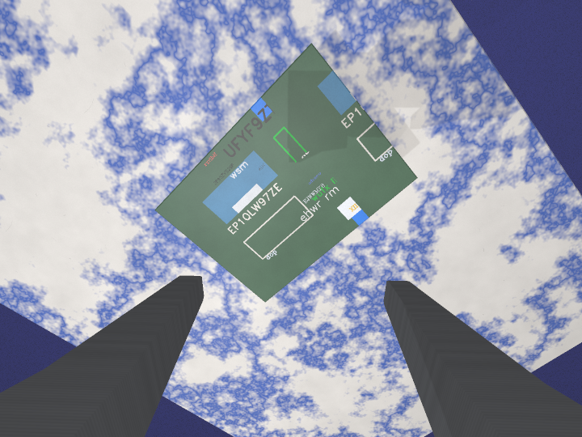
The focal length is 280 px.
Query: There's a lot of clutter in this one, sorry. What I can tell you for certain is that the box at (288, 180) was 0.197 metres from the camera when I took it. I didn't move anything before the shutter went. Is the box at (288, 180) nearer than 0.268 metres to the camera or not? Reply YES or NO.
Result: YES
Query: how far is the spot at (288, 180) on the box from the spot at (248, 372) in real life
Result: 0.287 metres
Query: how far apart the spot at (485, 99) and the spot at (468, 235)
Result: 0.136 metres
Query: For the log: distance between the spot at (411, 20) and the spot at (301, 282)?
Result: 0.265 metres
